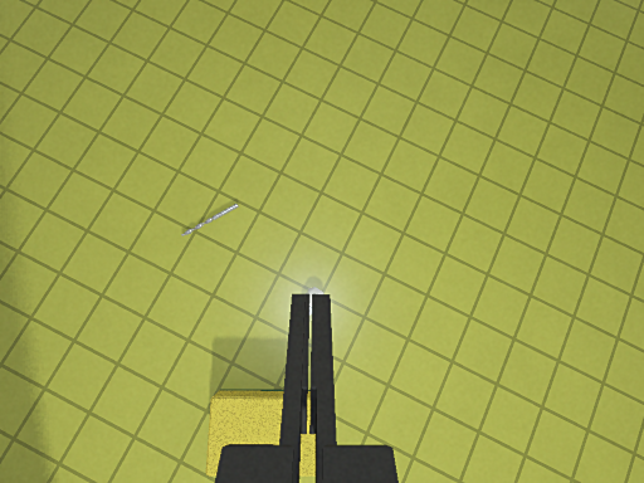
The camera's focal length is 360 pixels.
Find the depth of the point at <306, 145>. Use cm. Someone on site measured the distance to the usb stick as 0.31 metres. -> Its depth is about 44.9 cm.
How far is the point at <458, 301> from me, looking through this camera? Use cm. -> Roughly 42.1 cm from the viewpoint.
